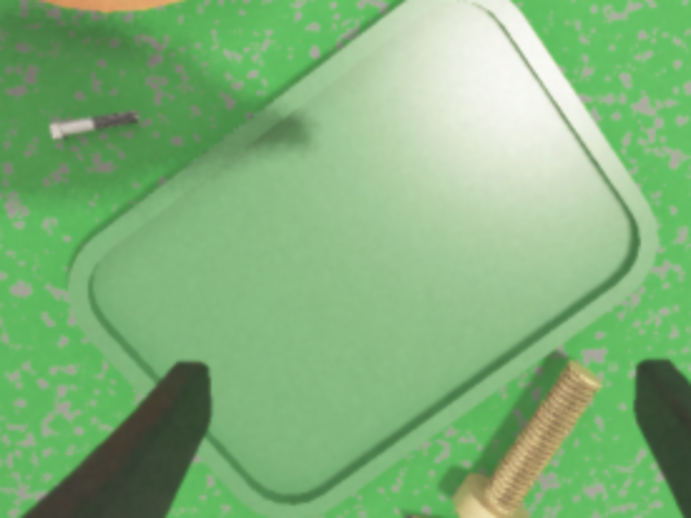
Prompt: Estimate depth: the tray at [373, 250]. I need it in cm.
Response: About 30.8 cm.

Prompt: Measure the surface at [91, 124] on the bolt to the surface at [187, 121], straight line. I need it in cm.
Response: Roughly 3.3 cm in a straight line.

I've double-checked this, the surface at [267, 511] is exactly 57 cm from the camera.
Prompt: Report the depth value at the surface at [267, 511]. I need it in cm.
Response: I'll go with the given 57 cm.

